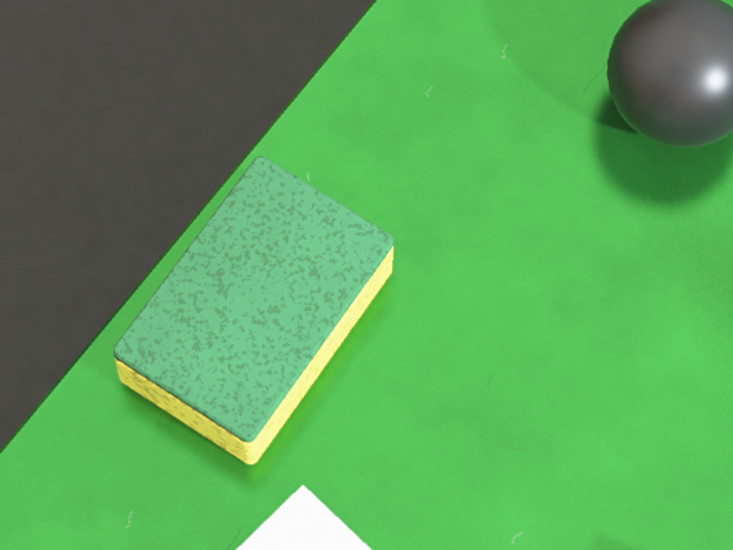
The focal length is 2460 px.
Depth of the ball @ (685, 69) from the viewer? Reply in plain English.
1022 millimeters.
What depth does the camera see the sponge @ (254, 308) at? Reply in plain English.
About 1011 millimeters.
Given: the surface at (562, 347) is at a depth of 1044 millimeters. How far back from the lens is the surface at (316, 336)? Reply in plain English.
That's 1007 millimeters.
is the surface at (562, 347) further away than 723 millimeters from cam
yes
